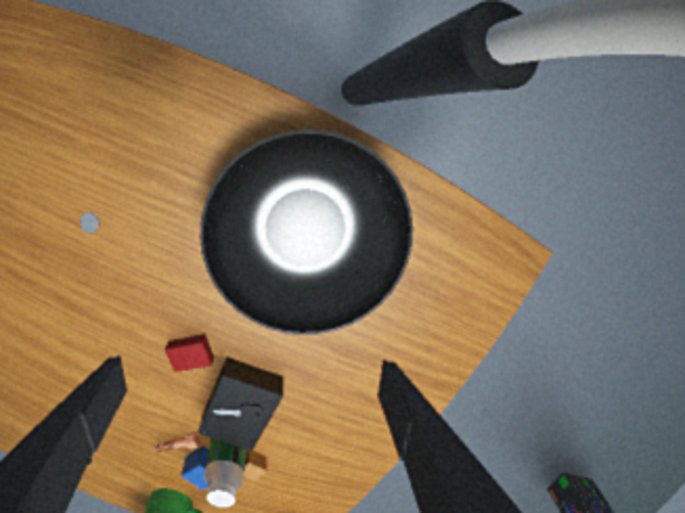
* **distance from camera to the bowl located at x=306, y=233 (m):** 0.378
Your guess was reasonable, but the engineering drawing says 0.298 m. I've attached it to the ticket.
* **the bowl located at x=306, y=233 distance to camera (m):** 0.298
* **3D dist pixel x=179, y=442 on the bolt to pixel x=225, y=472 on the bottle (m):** 0.073
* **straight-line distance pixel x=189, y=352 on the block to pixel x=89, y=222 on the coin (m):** 0.135
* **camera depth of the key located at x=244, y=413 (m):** 0.313
